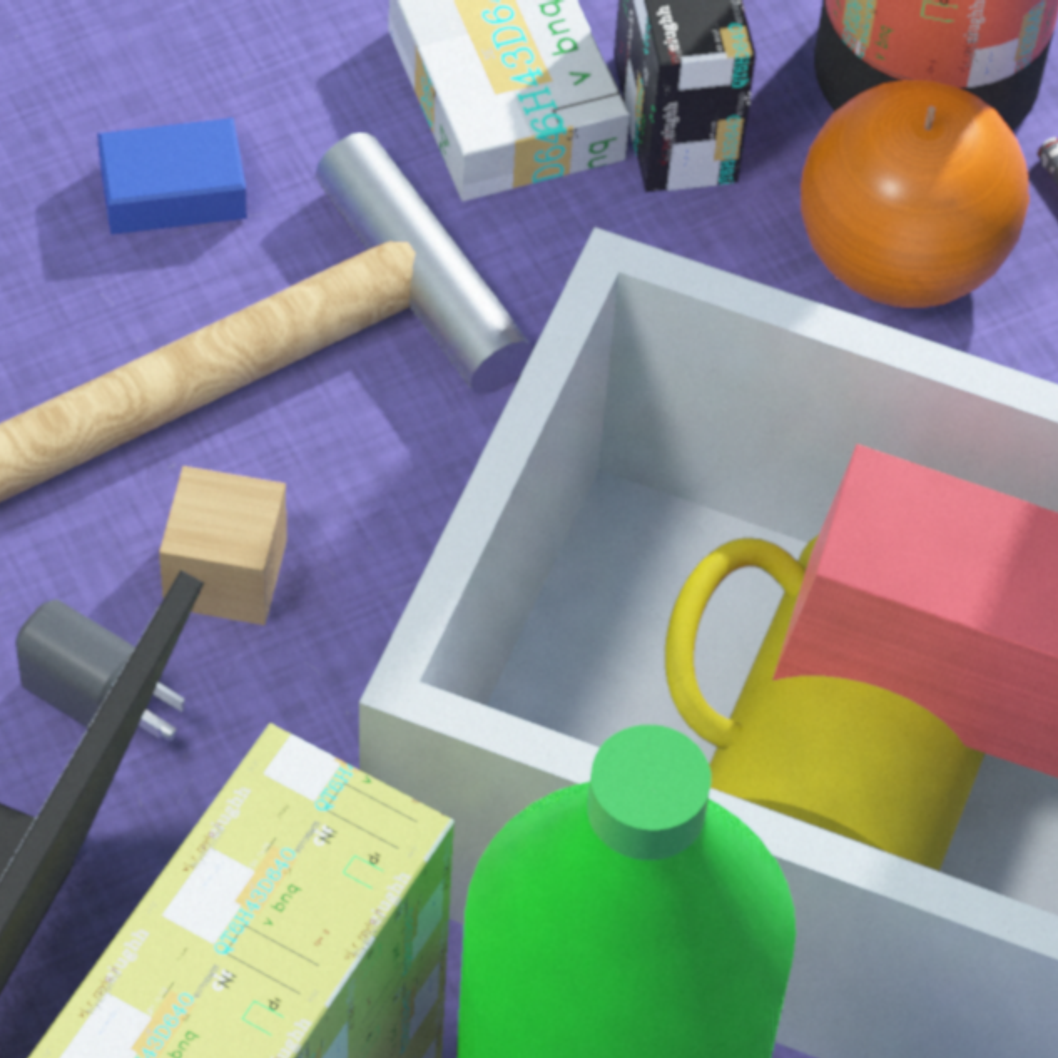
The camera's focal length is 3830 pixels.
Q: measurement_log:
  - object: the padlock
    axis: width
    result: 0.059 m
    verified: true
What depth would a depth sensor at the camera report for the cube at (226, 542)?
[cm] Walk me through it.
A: Physical size ≈ 4.1 cm
Edge pixels: (164, 535), (281, 555)
Apparent size = √((281 − 164)² + (555 − 535)²) = 119 px
Distance = focal length × physical size ÷ apparent size = 3830 × 4.1 ÷ 119 = 132.0 cm
